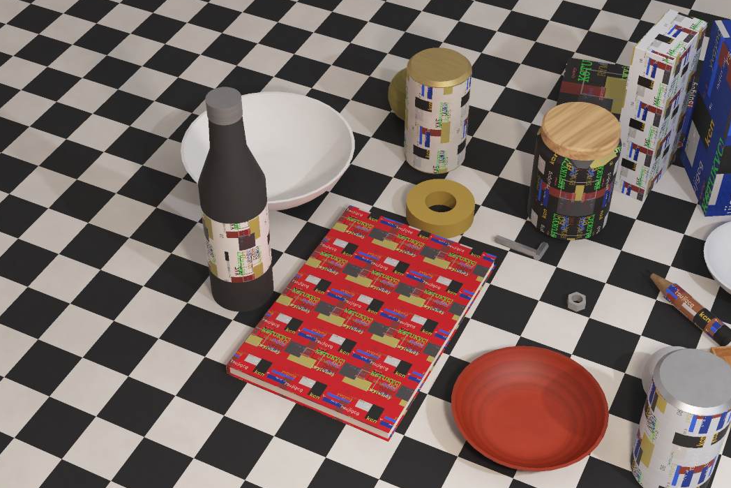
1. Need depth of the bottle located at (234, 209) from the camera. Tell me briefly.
Estimated at 1041 mm.
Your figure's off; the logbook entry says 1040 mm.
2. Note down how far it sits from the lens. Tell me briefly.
It's 1040 mm.
